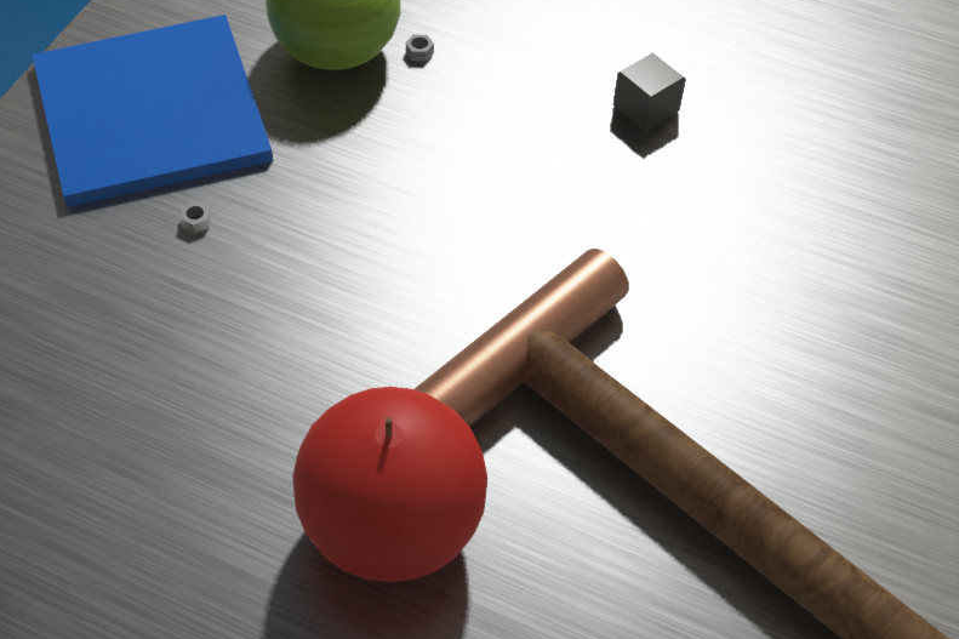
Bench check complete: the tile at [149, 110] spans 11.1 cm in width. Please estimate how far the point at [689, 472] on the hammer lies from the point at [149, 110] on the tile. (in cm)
I get 35.6 cm.
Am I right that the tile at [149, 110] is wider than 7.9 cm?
Yes
